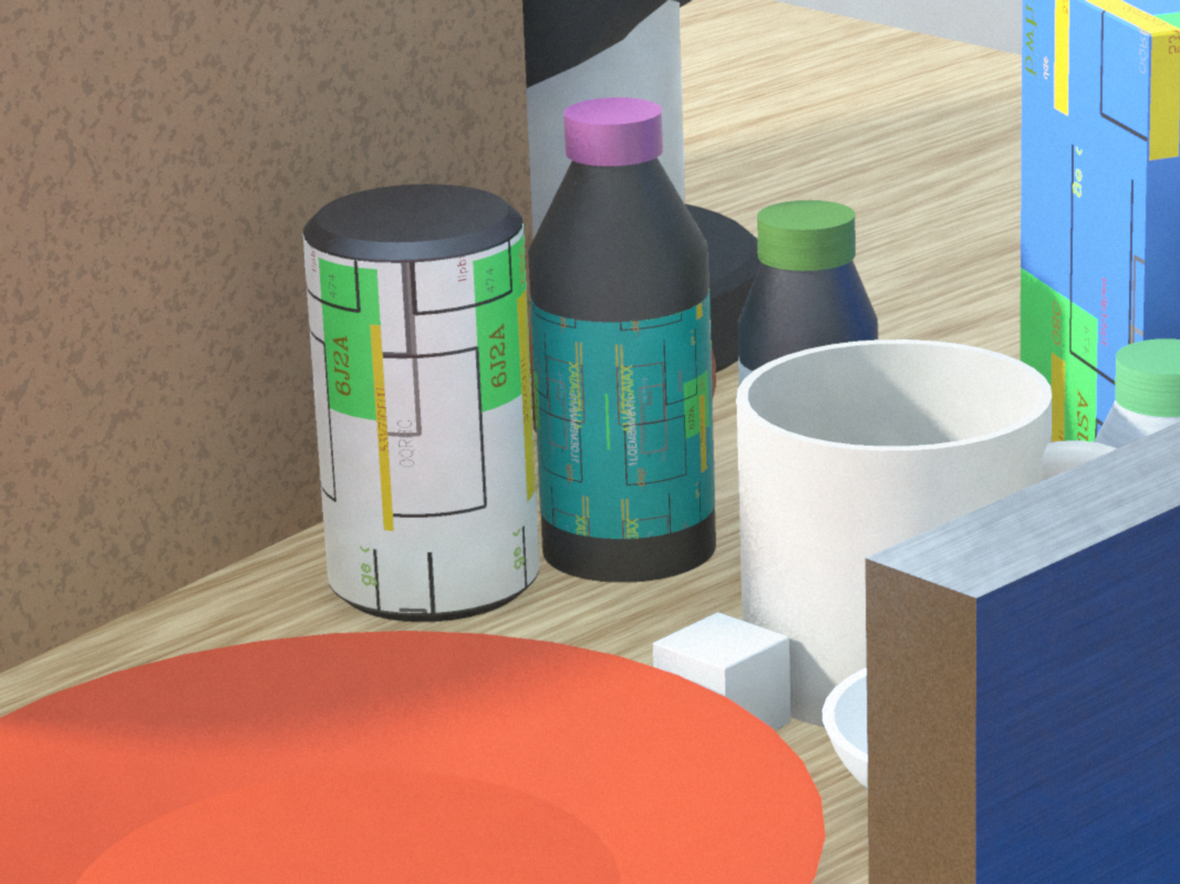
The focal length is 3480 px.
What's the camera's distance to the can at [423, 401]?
40.7 inches.

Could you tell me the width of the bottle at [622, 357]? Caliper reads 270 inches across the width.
Roughly 2.2 inches. The 270 inches figure must have the wrong number or unit.

